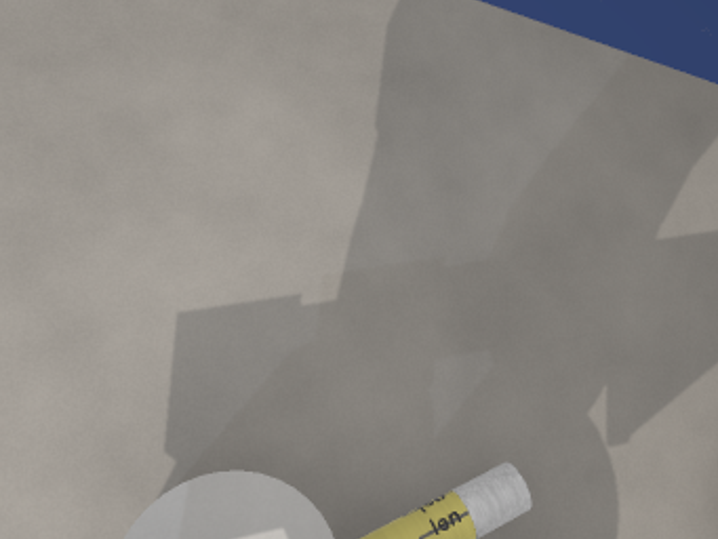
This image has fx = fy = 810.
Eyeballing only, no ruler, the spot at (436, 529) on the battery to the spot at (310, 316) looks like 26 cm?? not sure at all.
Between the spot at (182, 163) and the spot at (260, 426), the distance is 7.7 cm.
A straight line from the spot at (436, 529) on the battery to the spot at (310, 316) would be 6.7 cm long.
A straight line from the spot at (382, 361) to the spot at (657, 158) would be 11.9 cm long.
